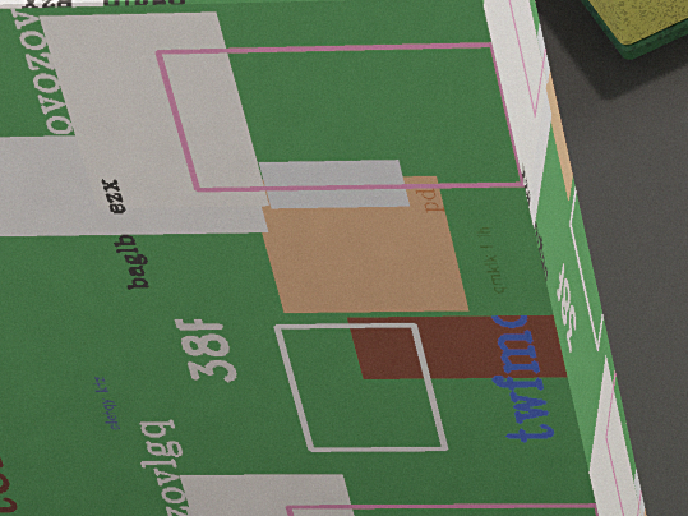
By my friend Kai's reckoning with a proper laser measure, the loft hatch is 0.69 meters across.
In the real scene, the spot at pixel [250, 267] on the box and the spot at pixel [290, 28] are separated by 0.1 meters, point to point.
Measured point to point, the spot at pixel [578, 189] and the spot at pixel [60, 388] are 0.26 meters apart.
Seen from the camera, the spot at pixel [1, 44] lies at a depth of 1.53 meters.
